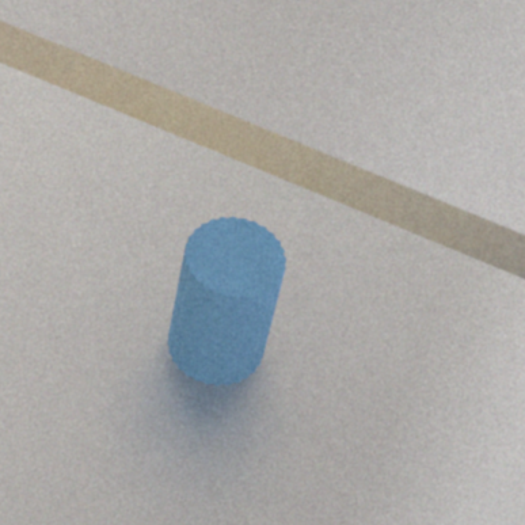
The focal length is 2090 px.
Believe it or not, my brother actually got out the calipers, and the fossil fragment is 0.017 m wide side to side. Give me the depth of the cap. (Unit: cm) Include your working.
Physical span ≈ 2.0 cm
Edges: (176, 291), (275, 310)
Span in pixels = √((275 - 176)² + (310 - 291)²) = 101 px
Depth = focal length · physical span / span in pixels = 2090 · 2.0 / 101 = 41.4 cm
